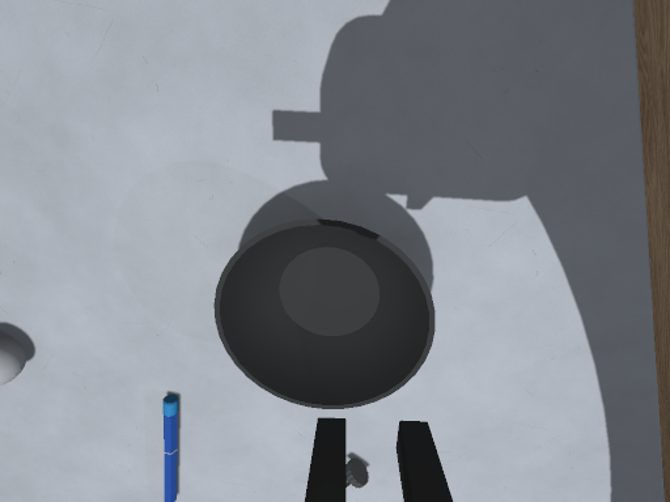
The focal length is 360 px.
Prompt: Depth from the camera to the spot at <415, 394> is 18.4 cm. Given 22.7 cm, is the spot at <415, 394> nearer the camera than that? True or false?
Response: true

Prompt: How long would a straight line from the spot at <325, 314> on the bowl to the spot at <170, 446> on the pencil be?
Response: 12.5 cm

